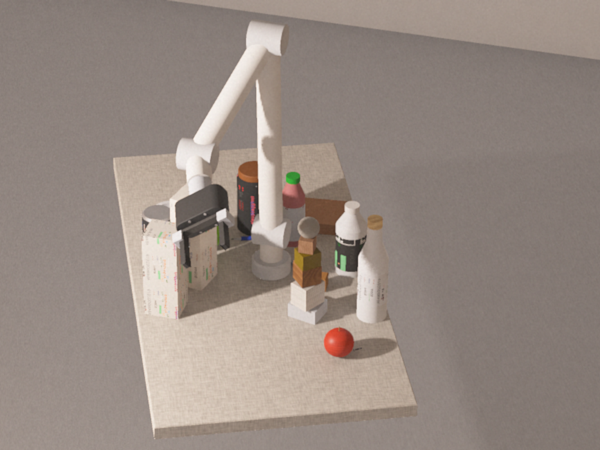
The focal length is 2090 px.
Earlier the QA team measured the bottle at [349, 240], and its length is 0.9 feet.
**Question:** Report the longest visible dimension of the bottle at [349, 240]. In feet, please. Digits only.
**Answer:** 0.9

